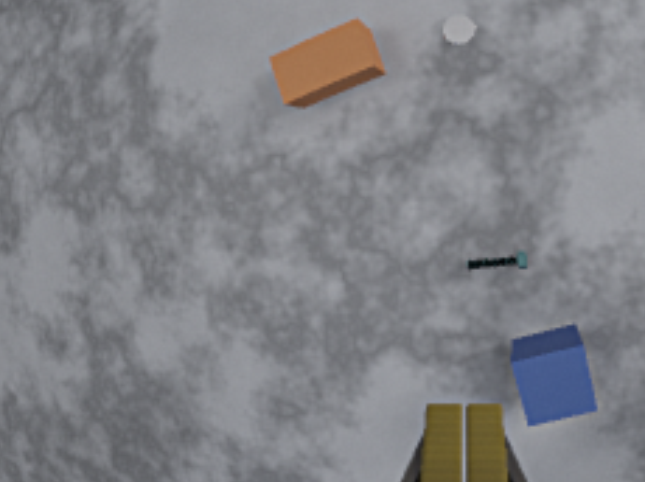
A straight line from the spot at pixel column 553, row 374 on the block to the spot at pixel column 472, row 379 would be 0.064 m long.
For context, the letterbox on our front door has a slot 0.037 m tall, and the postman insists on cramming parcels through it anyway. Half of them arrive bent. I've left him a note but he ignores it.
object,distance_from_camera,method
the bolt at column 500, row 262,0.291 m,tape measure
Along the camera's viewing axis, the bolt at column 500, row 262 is 0.291 m out.
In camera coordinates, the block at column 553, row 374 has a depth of 0.257 m.
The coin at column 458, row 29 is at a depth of 0.287 m.
